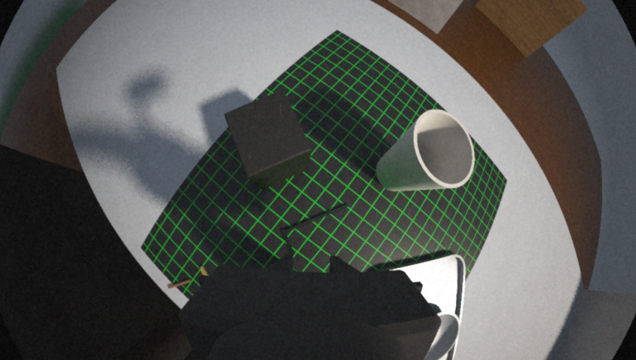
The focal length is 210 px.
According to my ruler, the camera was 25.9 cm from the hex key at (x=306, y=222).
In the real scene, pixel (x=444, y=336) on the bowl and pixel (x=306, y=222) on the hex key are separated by 30 cm, point to point.
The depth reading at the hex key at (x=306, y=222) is 25.9 cm.
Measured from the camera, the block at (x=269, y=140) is 18.3 cm away.
